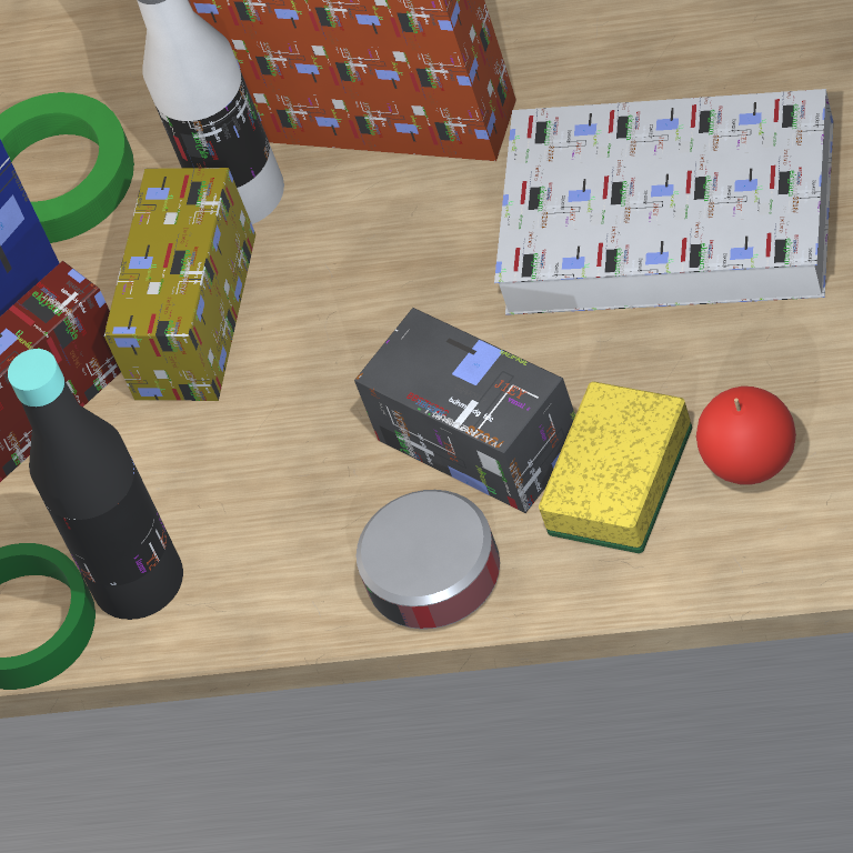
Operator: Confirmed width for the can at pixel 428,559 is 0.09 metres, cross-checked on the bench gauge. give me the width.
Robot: 0.09 metres
